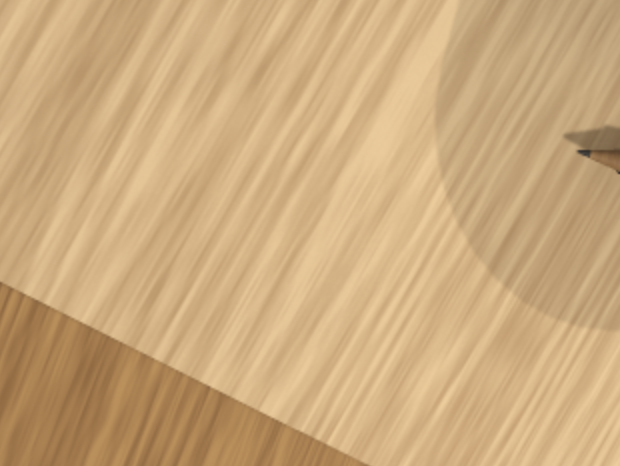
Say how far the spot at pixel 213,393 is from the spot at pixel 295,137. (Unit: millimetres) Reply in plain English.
roughly 76 millimeters
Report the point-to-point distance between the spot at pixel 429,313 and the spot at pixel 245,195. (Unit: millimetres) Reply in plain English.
Estimated: 64 millimeters.
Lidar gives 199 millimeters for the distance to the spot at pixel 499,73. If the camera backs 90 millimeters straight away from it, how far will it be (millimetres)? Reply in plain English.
That would be 289 millimeters.
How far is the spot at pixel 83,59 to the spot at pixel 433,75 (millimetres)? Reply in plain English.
It comes to 94 millimeters.
